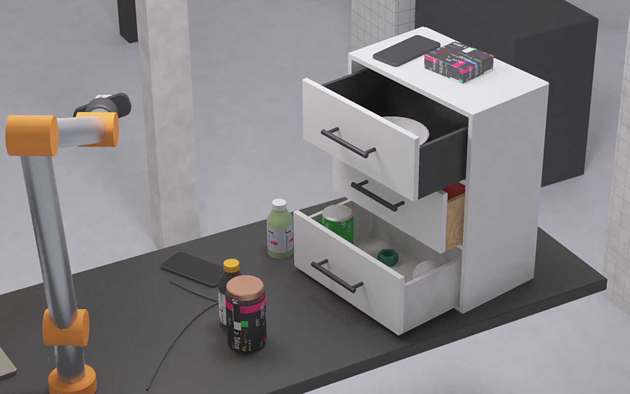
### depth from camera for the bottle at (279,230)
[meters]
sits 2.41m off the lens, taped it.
2.41

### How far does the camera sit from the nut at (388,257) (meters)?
2.39

